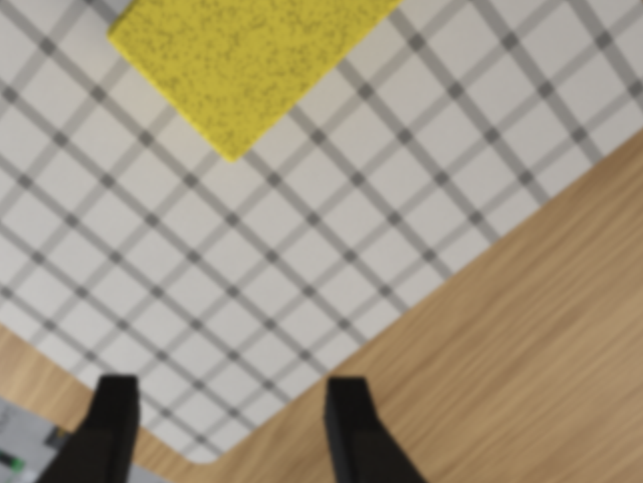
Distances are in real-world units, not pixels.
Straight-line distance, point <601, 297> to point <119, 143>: 0.214 metres.
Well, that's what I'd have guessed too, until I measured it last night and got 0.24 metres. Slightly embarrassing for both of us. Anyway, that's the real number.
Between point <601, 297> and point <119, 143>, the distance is 0.24 metres.
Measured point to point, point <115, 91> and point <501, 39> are 0.156 metres apart.
